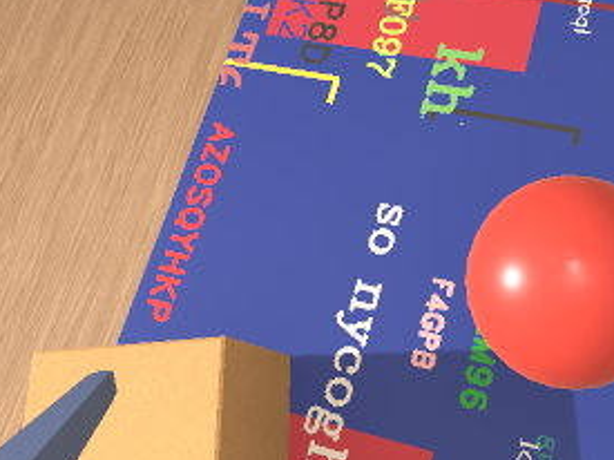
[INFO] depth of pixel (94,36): 1.544 m
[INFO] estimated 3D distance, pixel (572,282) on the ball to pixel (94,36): 1.524 m
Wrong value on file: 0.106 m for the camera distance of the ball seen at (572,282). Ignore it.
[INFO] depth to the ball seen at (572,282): 0.156 m
